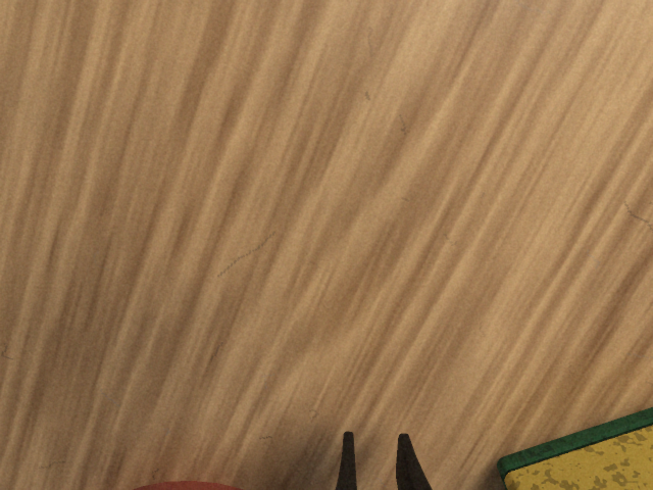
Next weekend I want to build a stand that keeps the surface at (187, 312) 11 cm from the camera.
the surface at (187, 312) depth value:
14 cm.
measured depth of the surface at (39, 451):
15 cm.
